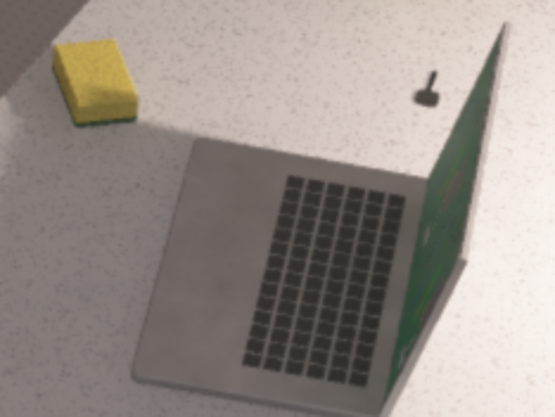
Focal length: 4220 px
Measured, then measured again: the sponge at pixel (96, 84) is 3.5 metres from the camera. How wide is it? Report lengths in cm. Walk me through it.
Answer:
Distance from the camera = 350.0 cm (your figure)
Endpoints: (62, 96), (126, 71)
Span in the image = sqrt((126 - 62)^2 + (96 - 71)^2) = 69 px
Physical span = distance from the camera * span in the image / focal length = 350.0 * 69 / 4220 = 5.7 cm
